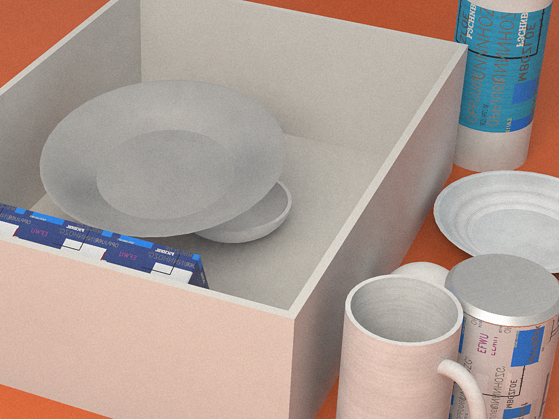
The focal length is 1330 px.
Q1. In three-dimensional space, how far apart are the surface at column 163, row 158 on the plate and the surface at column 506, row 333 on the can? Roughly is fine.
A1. Approx. 0.33 metres

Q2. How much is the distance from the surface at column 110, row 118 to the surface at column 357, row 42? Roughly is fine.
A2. Approx. 0.22 metres

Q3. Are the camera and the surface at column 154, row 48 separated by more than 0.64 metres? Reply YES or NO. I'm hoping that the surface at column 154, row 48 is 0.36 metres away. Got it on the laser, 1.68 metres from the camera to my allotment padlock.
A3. YES

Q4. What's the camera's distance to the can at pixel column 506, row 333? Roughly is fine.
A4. Approx. 0.8 metres

